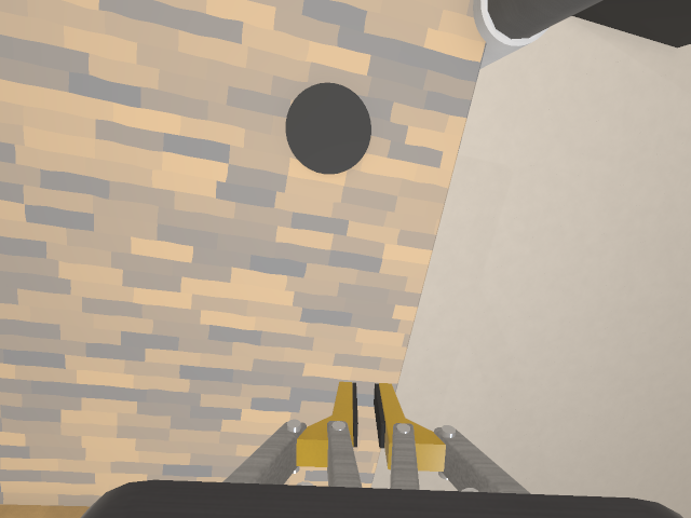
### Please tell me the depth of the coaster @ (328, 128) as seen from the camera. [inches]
About 15 in.

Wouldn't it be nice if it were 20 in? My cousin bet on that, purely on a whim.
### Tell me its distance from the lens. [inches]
About 15 in.

